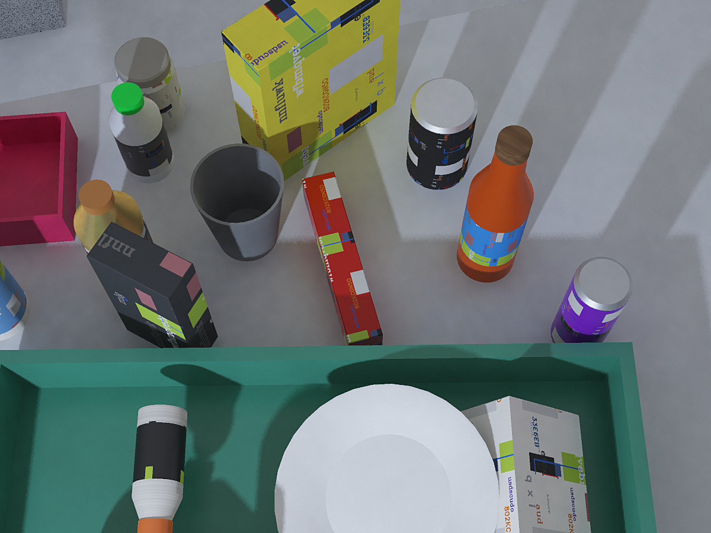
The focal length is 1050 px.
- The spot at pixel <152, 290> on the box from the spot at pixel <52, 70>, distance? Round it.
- Around 1.43 metres.
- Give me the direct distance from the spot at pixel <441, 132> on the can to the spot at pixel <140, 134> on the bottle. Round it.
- Around 0.3 metres.
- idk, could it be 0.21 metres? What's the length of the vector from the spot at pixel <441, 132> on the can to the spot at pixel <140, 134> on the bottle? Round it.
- Around 0.3 metres.
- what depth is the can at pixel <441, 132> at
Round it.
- Around 1.03 metres.
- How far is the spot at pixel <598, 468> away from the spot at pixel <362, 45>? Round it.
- Around 0.47 metres.
